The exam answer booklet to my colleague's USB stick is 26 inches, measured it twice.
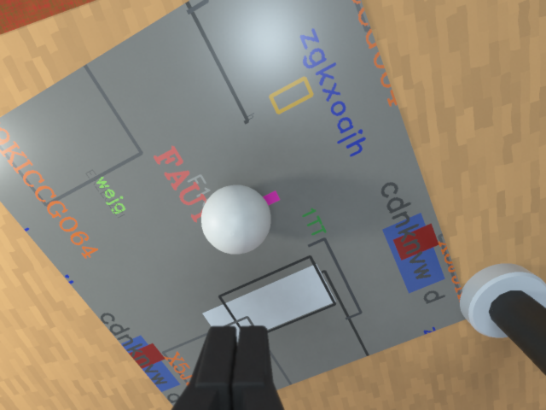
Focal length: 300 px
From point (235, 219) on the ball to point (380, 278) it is 7.8 inches.
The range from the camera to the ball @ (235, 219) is 10.1 inches.
